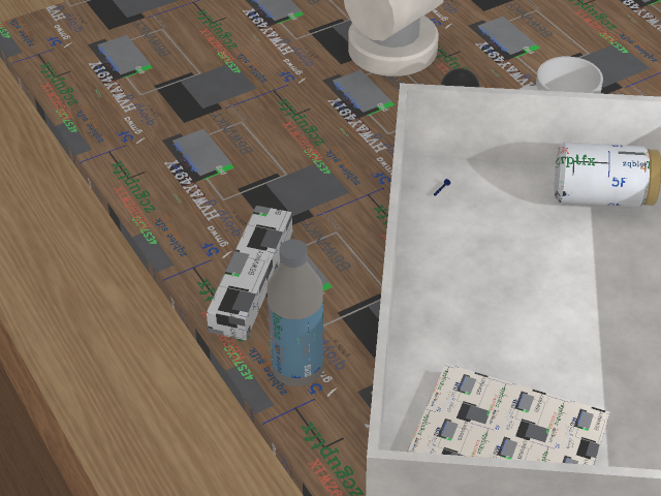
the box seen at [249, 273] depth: 5.2 feet
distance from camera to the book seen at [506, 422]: 4.8 feet
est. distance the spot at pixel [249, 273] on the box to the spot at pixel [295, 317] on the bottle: 0.6 feet
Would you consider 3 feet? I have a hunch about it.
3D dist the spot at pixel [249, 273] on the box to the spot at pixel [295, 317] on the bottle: 0.6 feet
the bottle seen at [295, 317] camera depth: 4.7 feet
